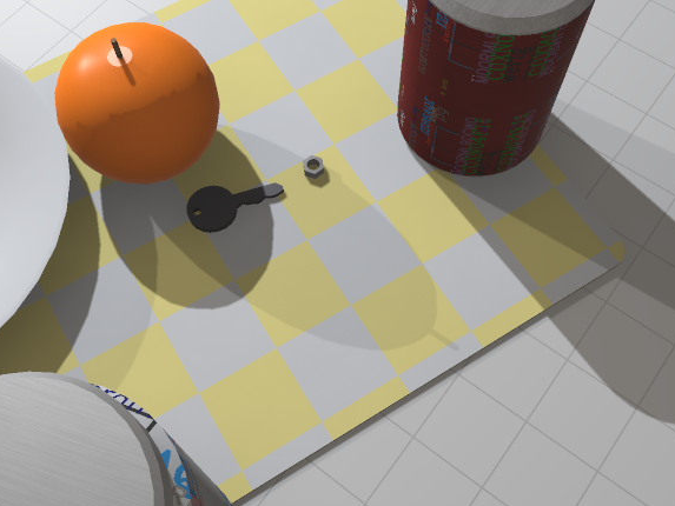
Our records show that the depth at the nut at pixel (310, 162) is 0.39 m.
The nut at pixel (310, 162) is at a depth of 0.39 m.
